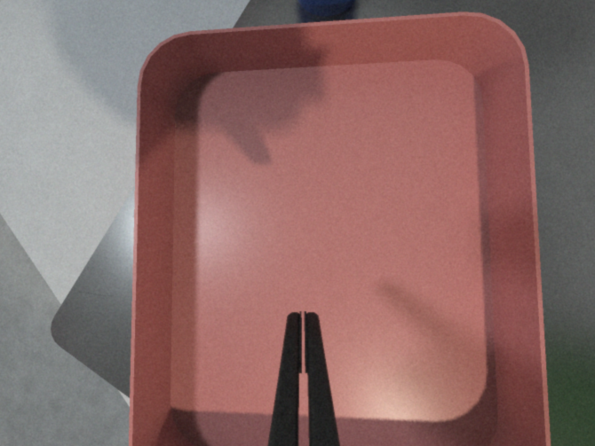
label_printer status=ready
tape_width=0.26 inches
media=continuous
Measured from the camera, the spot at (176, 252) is 8 inches away.
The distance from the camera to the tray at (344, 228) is 7.6 inches.
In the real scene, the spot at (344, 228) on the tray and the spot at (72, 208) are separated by 8 inches, point to point.
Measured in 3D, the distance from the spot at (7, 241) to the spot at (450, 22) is 57.9 inches.
